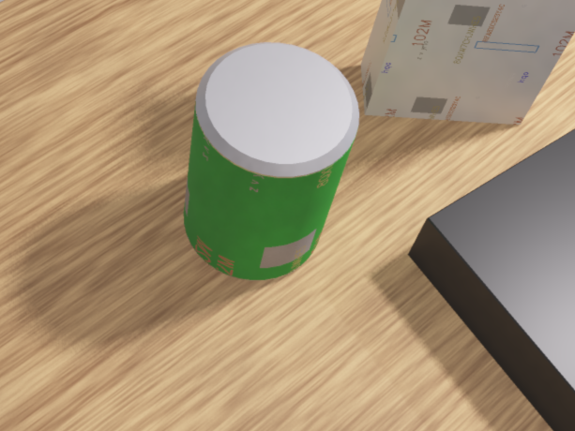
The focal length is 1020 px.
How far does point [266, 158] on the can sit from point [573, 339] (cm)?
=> 17.9 cm
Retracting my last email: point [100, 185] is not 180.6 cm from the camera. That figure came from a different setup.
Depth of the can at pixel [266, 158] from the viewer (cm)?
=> 43.6 cm
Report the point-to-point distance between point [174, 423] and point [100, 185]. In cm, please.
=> 13.8 cm
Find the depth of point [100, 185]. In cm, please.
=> 54.5 cm
